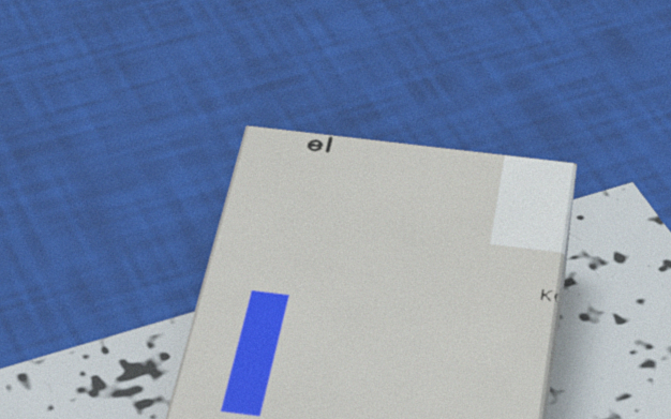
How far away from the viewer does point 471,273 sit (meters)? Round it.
0.6 metres
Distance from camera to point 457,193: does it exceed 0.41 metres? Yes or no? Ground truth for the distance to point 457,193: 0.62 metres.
Yes
